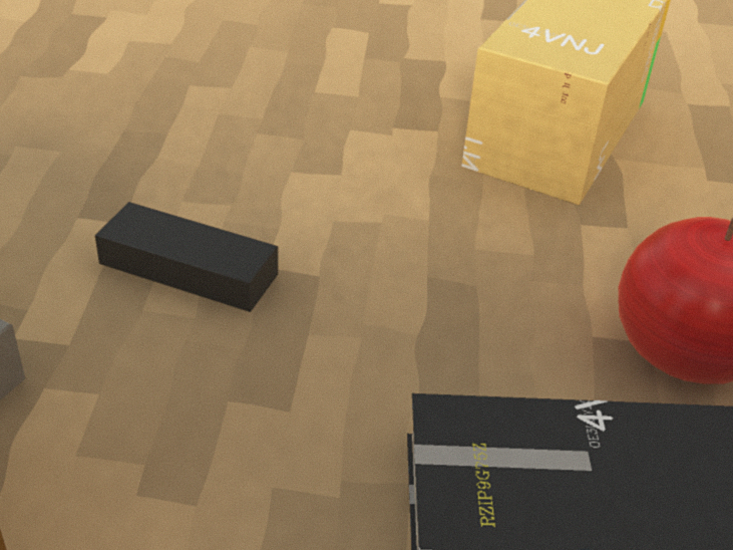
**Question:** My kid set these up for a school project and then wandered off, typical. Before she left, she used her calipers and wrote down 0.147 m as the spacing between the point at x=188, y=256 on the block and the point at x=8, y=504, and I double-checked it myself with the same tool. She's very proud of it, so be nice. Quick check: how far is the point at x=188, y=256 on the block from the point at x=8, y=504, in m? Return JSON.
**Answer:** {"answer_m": 0.147}

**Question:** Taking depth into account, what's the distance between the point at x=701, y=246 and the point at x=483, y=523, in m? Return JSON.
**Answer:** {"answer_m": 0.159}

